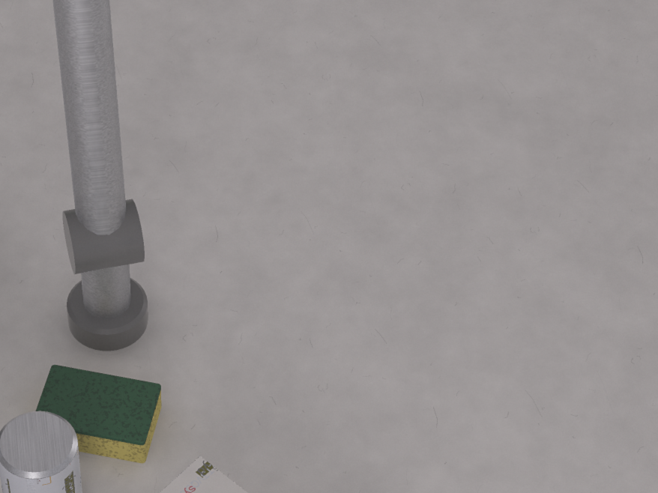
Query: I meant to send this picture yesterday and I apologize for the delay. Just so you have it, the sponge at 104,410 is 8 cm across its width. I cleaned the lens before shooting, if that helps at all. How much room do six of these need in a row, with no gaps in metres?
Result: That would be 0.48 meters.
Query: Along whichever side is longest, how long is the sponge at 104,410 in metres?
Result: 0.12 meters.
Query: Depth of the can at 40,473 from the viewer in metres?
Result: Depth: 1.39 meters.
